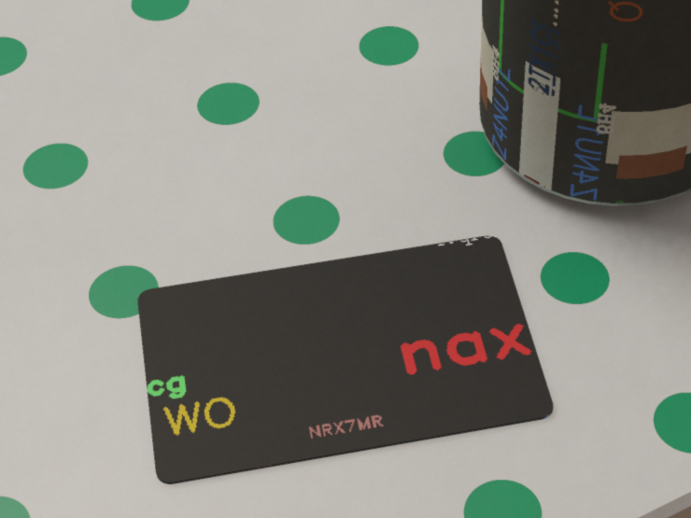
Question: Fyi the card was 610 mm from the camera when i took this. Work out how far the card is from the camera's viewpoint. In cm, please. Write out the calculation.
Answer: Distance = 61.0 cm (from the question)
No estimate is needed, so the answer is 61.0 cm.
